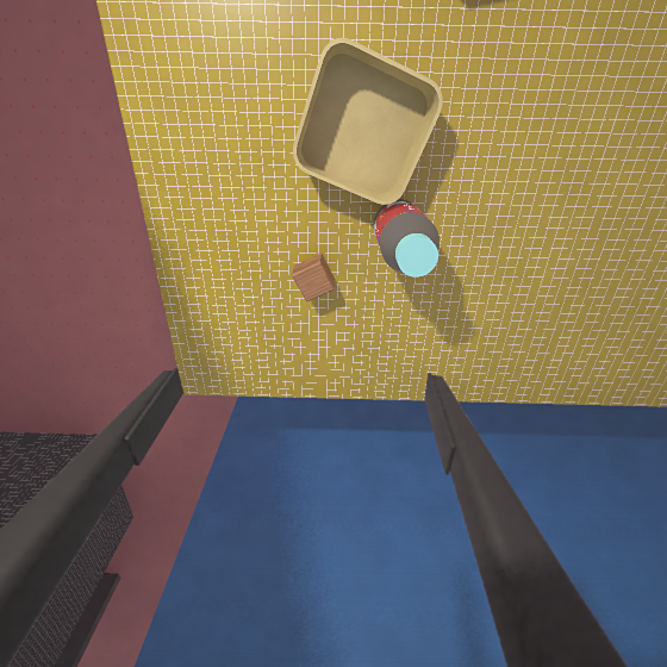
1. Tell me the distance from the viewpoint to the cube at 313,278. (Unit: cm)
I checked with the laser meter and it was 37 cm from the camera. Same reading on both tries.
37 cm
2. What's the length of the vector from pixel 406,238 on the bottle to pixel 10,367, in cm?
160.4 cm
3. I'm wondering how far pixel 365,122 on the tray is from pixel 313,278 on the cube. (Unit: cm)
14.7 cm
